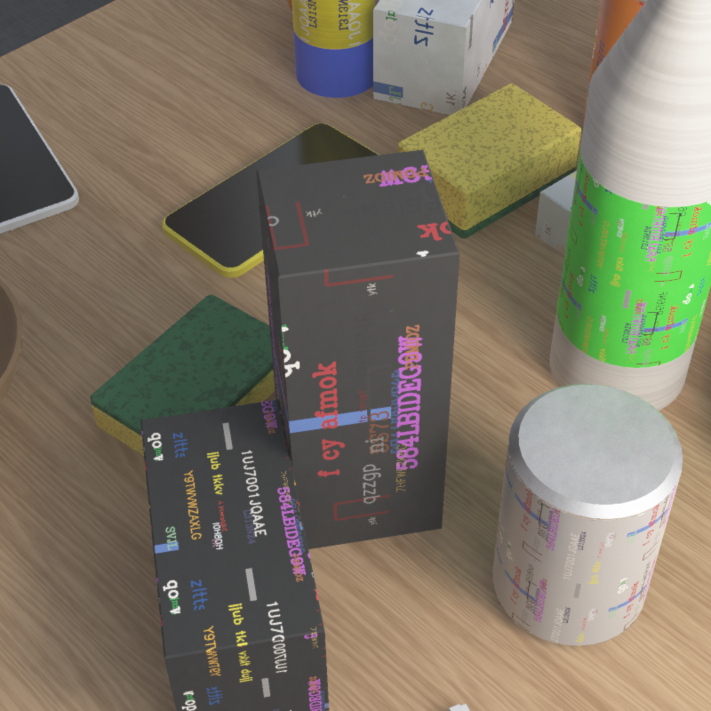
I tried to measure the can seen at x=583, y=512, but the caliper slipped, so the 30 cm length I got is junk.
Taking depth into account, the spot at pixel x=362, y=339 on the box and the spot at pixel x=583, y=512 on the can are 12 cm apart.
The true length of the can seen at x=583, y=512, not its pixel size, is 13 cm.
